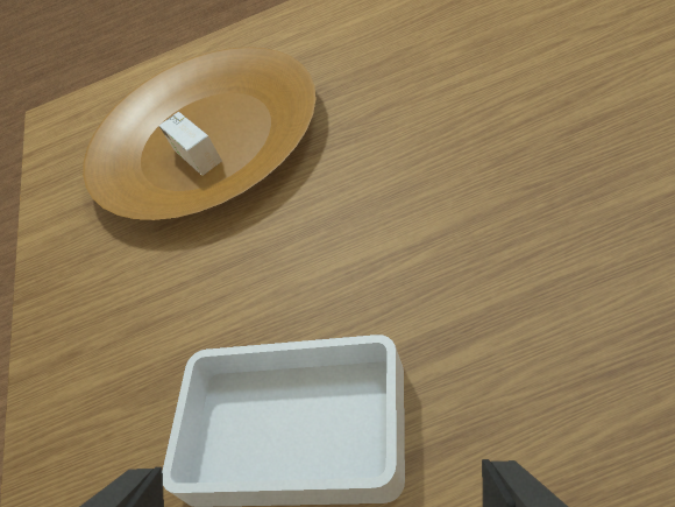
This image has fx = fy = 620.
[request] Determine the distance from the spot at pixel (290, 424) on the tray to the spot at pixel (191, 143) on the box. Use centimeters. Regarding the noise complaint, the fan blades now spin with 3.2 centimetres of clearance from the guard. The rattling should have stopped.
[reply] 29.5 centimetres.
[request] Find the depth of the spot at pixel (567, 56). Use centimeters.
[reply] 58.9 centimetres.
